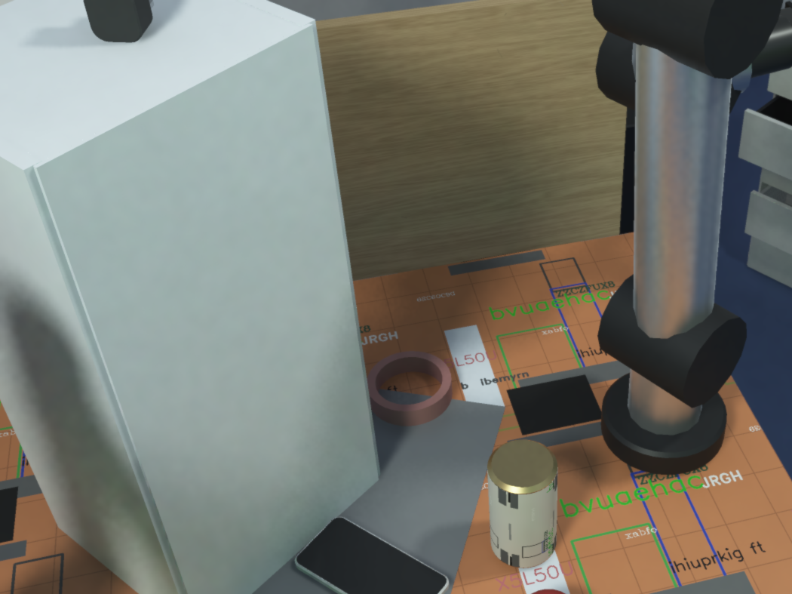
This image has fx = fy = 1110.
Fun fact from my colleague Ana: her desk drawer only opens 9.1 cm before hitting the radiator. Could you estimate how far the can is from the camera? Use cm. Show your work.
Real size: about 6.4 cm
Opposite edges: (489, 503), (557, 503)
Size in pixels = 557 - 489 = 68 px
Depth = focal length * real size / size in pixels = 1110 * 6.4 / 68 = 104.5 cm
